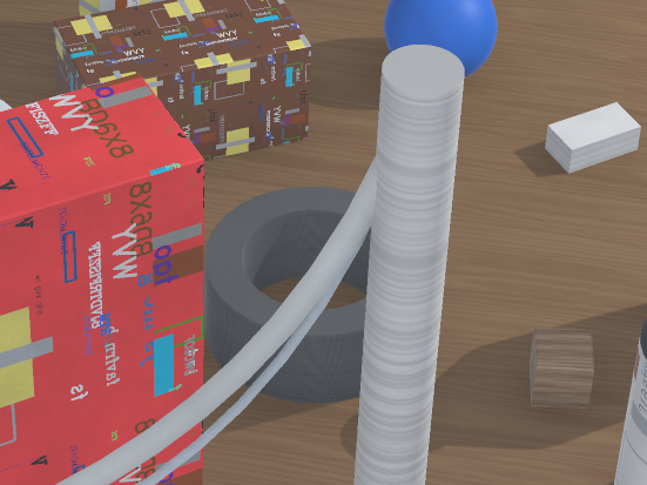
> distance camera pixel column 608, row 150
54 inches.
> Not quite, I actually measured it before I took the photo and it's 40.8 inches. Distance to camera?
40.8 inches.
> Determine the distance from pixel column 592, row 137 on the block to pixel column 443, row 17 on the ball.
3.3 inches.
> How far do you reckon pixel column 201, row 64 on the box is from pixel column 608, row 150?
7.2 inches.
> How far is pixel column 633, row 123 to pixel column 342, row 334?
8.1 inches.
